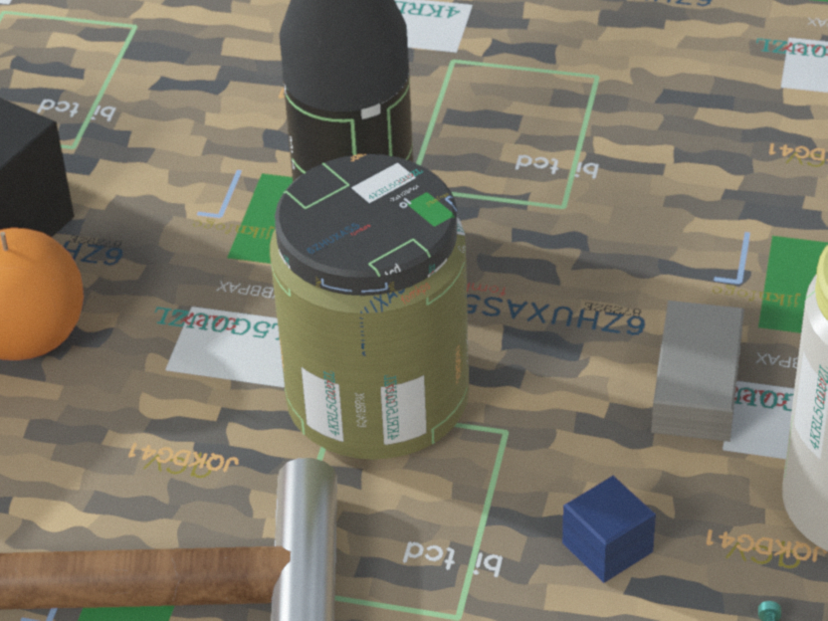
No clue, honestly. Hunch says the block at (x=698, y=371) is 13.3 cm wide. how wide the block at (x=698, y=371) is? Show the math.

Depth ≈ 100.4 cm
Edge pixels: (658, 366), (737, 375)
Span in the image = √((737 - 658)² + (375 - 366)²) = 80 px
Focal length ≈ 2180 px
Physical span = depth × span in the image / focal length = 100.4 × 80 / 2180 = 3.7 cm
